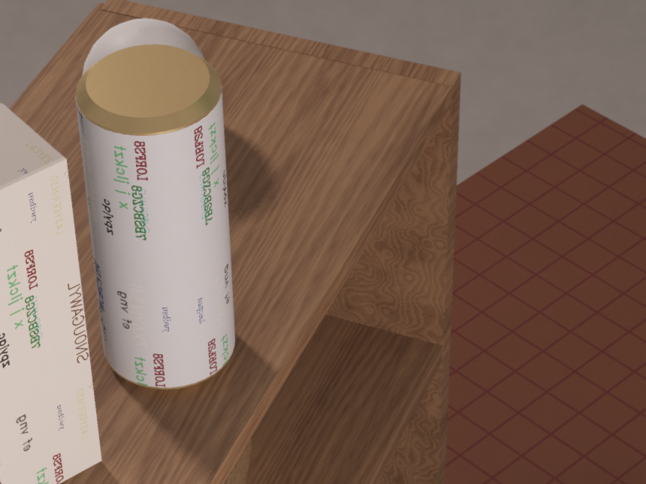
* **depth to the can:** 76.8 cm.
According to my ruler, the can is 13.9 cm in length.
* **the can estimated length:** 13.9 cm.
